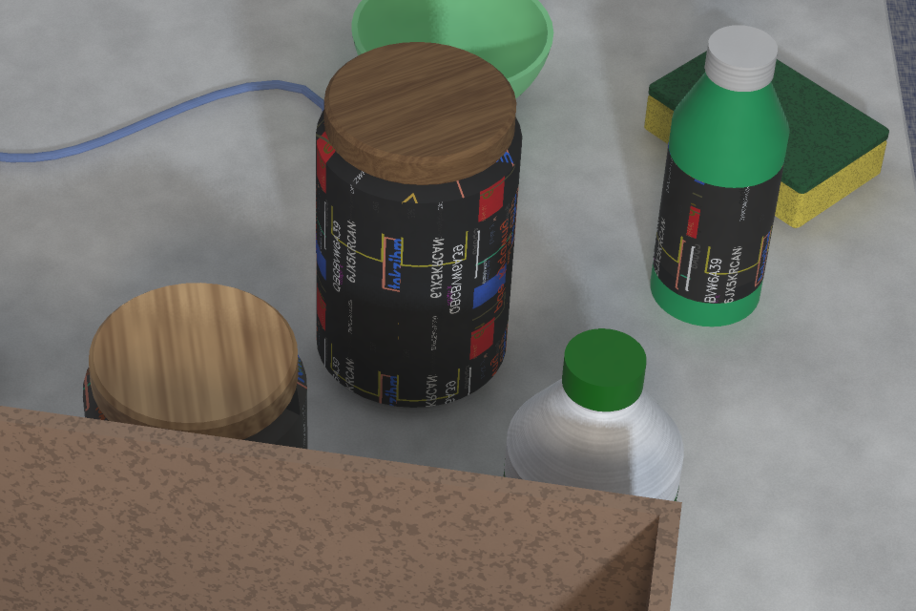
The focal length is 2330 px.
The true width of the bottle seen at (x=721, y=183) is 51 millimeters.
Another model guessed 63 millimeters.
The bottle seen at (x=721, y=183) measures 51 millimeters across.
